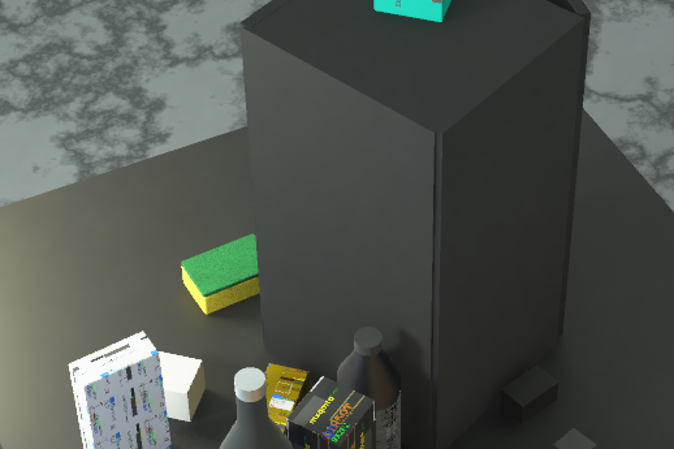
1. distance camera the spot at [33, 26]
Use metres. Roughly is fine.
About 3.8 meters.
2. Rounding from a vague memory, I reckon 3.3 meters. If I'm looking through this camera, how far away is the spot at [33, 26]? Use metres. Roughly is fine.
About 3.8 meters.
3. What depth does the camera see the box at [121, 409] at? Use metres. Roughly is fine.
About 2.1 meters.
